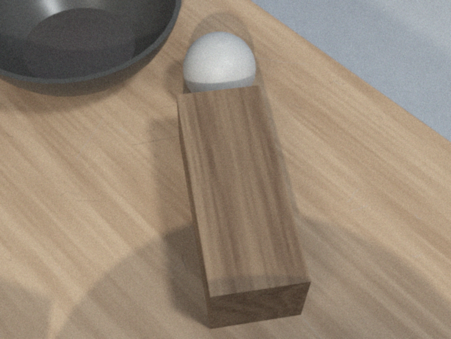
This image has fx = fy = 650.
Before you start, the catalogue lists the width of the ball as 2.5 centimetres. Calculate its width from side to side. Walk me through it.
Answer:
Actual span ≈ 2.5 cm (from the question)
No estimate is needed, so the answer is 2.5 cm.
